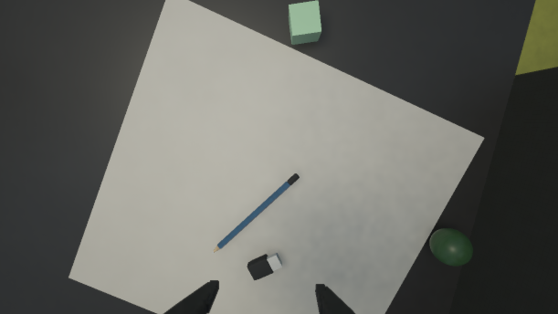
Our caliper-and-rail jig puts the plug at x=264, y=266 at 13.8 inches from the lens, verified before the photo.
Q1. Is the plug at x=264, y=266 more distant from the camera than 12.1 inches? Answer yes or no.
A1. Yes.

